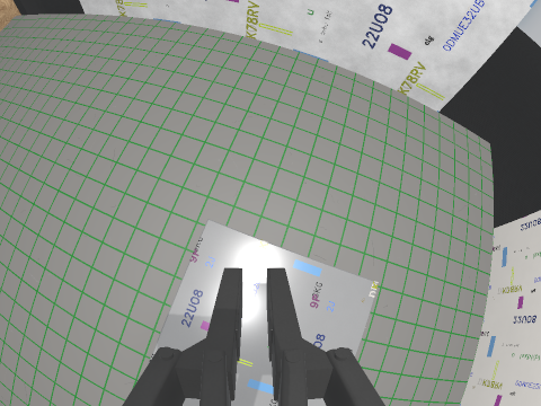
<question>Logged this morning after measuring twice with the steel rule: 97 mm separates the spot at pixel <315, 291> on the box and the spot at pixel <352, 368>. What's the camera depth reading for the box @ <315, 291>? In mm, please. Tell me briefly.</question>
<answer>167 mm from the camera.</answer>
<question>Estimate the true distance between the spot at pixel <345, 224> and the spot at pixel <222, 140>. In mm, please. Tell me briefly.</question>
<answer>Straight line: 142 mm.</answer>
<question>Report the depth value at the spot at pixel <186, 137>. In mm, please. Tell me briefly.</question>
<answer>265 mm from the camera.</answer>
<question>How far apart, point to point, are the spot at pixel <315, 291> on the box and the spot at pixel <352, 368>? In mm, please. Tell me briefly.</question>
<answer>Straight line: 97 mm.</answer>
